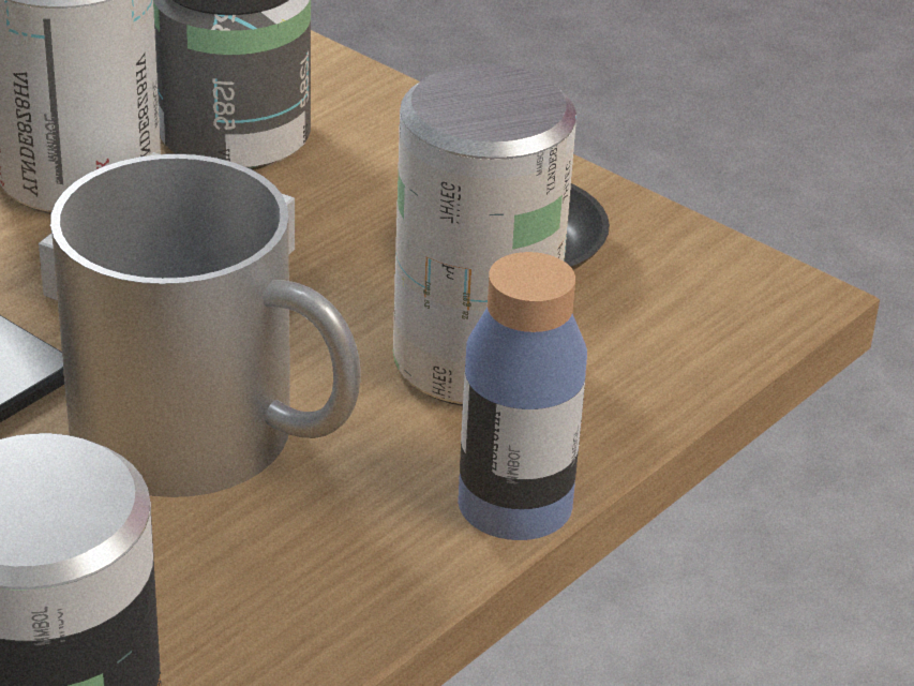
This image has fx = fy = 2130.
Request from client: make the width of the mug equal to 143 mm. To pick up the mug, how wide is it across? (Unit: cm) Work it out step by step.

Depth ≈ 76.6 cm
Endpoints: (60, 335), (338, 311)
Apparent size = √((338 − 60)² + (335 − 311)²) = 279 px
Physical size = depth × apparent size / focal length = 76.6 × 279 / 2130 = 10.0 cm
